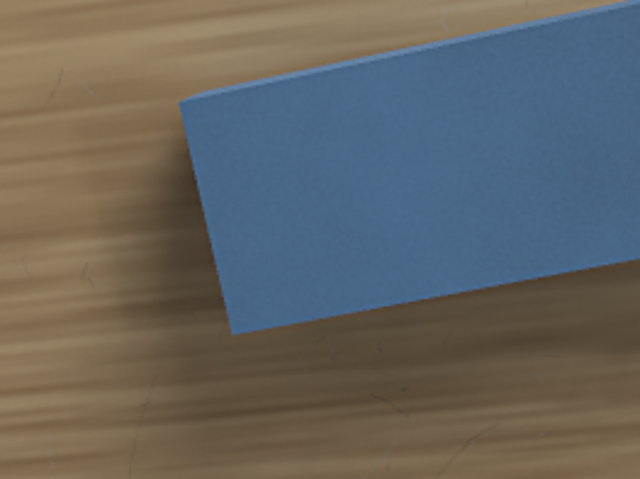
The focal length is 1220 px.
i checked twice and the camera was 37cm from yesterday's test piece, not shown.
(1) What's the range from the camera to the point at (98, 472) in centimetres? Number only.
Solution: 23.7
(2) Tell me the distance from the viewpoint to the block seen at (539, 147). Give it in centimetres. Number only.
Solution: 19.7
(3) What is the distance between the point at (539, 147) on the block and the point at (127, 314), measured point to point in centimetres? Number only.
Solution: 8.4
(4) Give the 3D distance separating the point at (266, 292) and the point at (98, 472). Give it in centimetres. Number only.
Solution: 6
